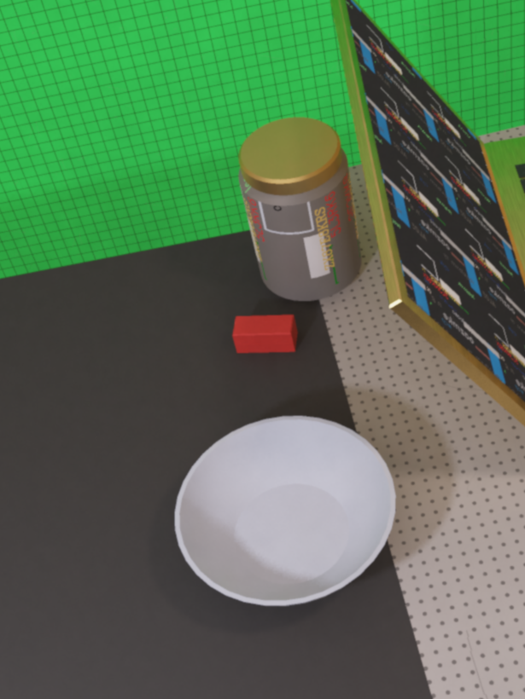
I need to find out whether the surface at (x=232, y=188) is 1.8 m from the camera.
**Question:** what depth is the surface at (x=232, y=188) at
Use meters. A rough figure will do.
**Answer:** 1.37 m.

